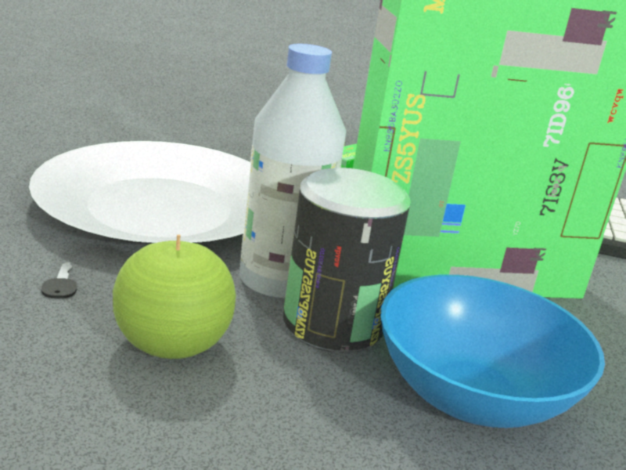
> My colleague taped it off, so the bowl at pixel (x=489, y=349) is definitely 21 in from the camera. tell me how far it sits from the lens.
It's 21 in, as stated.
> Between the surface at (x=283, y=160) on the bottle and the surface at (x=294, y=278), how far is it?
3.2 in
